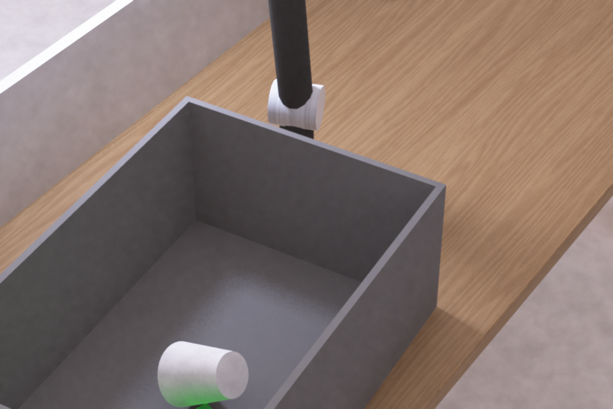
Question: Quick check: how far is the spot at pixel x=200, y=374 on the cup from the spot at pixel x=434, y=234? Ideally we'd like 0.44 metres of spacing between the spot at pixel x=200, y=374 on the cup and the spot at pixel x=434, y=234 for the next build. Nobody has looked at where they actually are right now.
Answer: 0.36 metres.

